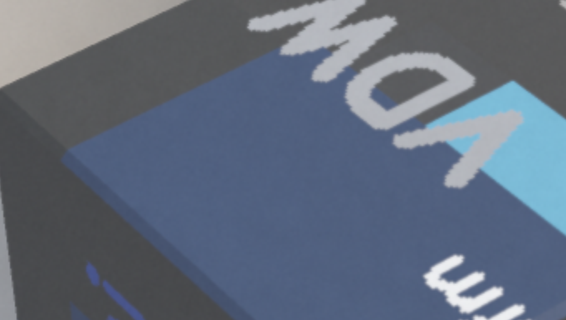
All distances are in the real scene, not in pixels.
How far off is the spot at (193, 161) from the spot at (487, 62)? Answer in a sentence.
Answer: It comes to 28 millimetres.
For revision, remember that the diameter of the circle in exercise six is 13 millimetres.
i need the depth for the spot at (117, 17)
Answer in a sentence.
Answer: It's 458 millimetres away.
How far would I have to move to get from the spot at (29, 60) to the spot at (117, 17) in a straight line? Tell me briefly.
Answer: Around 17 millimetres.
